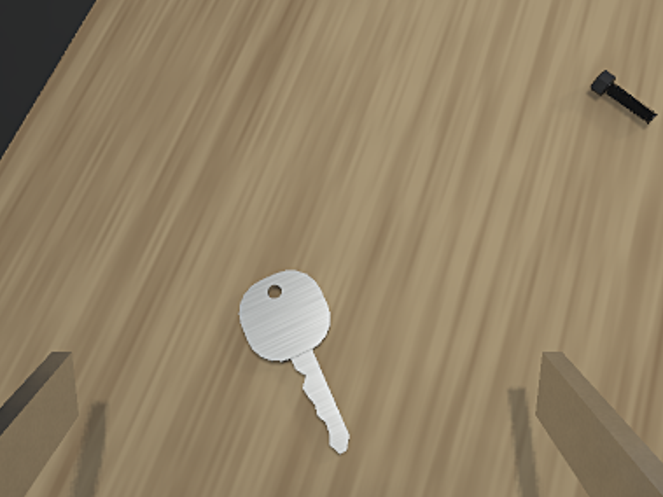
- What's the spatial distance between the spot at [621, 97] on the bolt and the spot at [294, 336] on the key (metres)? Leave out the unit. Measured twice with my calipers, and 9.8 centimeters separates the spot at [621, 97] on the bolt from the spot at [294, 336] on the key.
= 0.098
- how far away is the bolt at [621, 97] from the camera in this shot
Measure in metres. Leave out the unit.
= 0.147
